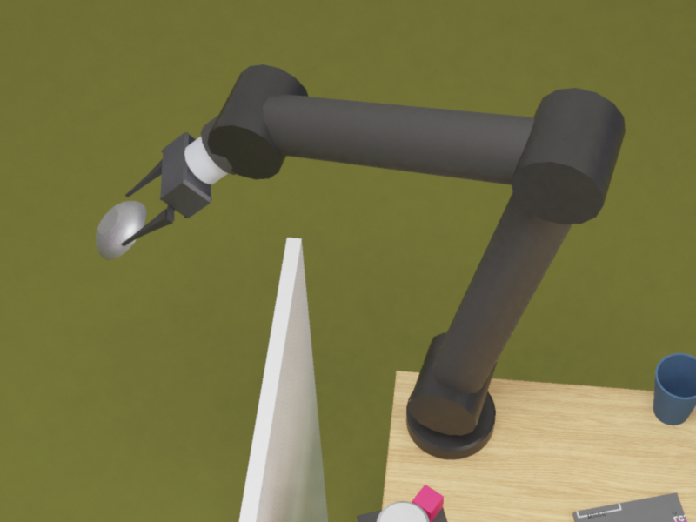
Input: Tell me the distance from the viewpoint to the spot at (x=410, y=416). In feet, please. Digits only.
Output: 7
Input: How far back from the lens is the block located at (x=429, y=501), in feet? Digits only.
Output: 6
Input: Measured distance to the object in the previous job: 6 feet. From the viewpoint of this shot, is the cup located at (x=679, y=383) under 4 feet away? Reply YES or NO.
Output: NO
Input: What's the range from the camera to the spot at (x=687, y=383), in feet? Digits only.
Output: 7
